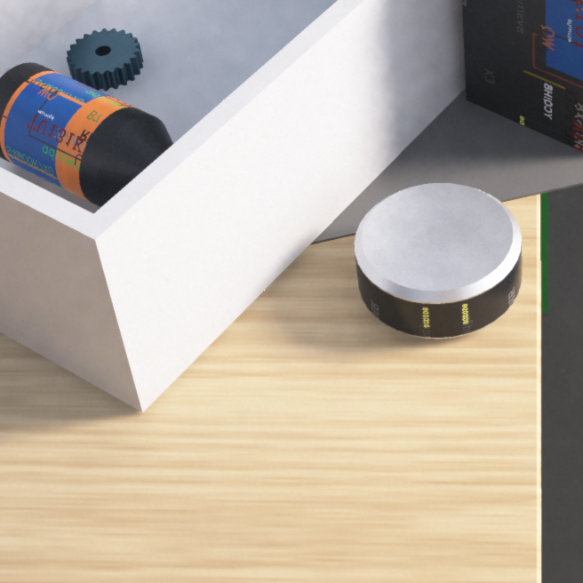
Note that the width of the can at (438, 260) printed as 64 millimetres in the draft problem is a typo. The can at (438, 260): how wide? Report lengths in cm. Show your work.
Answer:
Distance: about 79.6 cm
Endpoints: (355, 260), (521, 260)
Apparent span = 521 - 355 = 166 px
Focal length: about 1590 px
True span = distance * apparent span / focal length = 79.6 * 166 / 1590 = 8.3 cm
